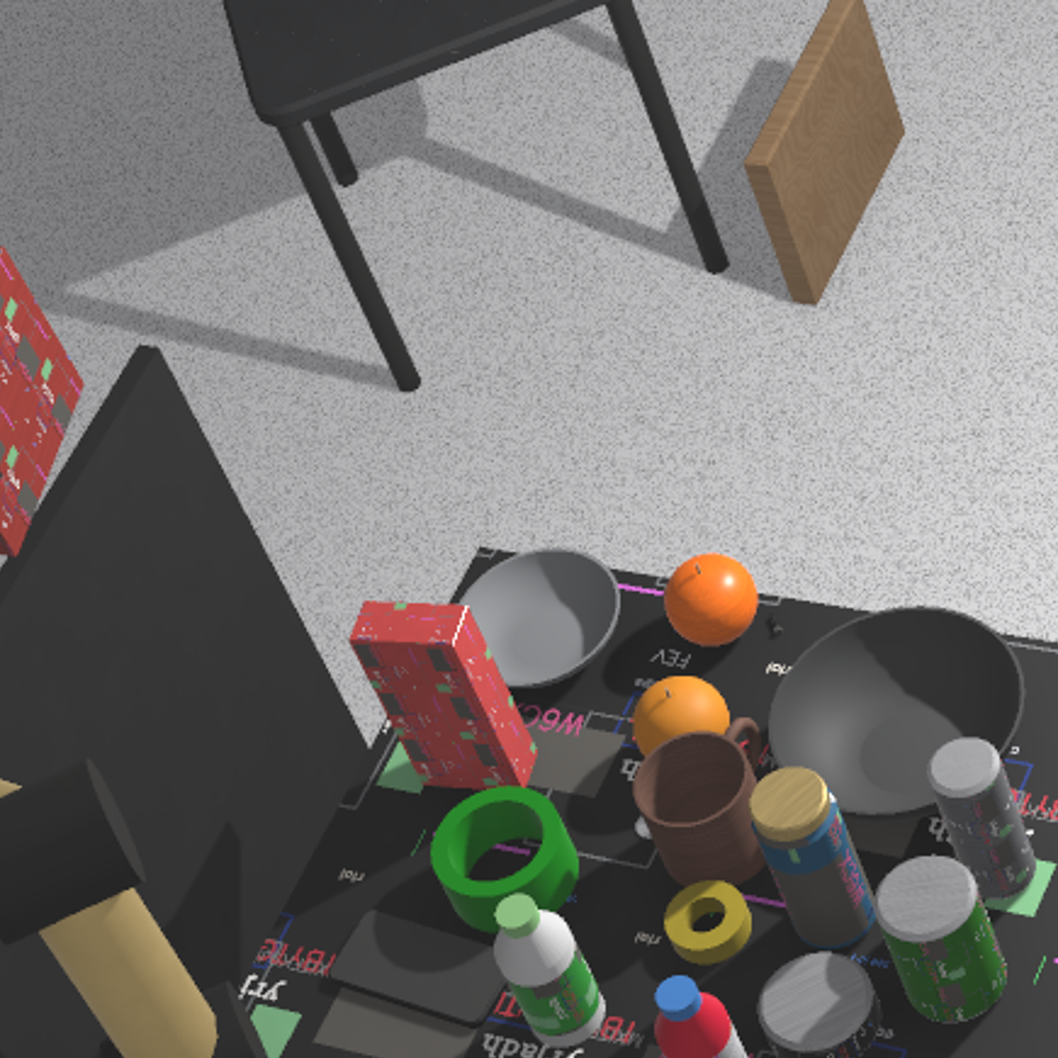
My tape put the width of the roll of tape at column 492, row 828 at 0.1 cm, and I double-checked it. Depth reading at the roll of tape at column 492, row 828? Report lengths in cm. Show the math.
0.1 cm can't be right, so I'll go by the picture.
Actual size ≈ 10.1 cm
Opposite edges: (444, 886), (565, 829)
Apparent size = √((565 - 444)² + (886 - 829)²) = 134 px
Focal length ≈ 4220 px
Distance from the camera = focal length · actual size / apparent size = 4220 · 10.1 / 134 = 318.1 cm
